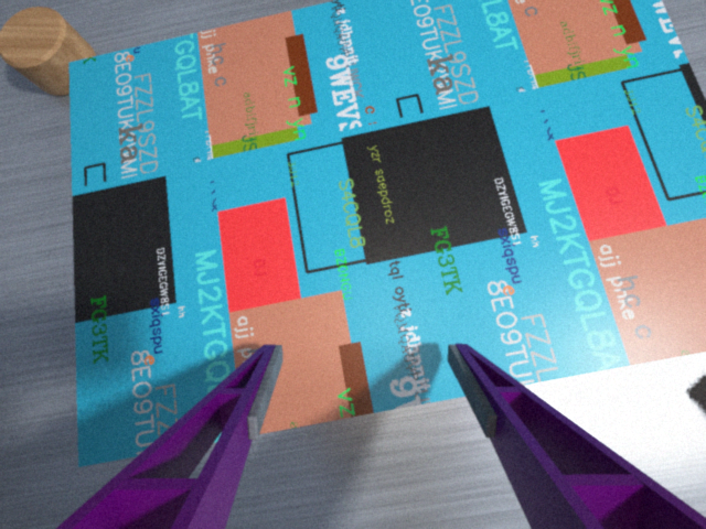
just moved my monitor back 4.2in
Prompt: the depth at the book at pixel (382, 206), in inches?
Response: approx. 5.8in

